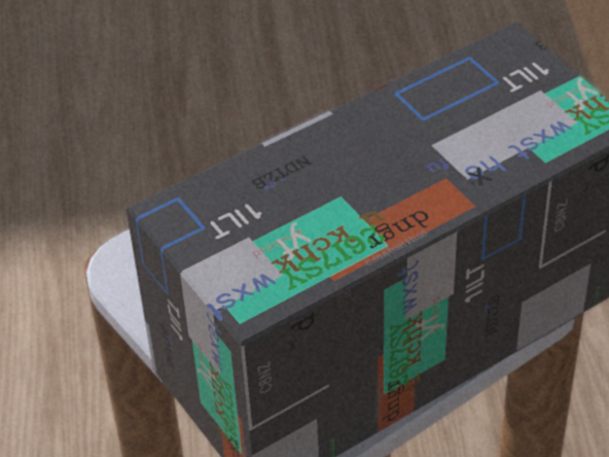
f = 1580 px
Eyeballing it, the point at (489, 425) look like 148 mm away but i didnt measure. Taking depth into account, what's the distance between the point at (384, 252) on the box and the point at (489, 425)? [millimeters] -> around 373 mm
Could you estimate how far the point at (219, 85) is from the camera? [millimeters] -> around 910 mm
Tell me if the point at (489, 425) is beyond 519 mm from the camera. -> yes
